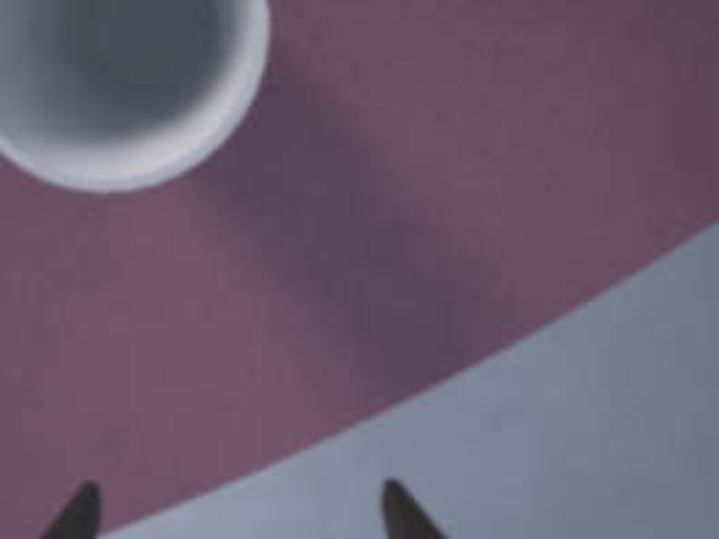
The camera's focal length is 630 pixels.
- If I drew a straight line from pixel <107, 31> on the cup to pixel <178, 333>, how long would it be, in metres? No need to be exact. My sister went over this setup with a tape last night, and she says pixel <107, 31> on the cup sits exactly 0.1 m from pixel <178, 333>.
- 0.1 m.
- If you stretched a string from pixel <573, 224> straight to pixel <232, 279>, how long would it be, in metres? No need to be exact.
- 0.12 m.
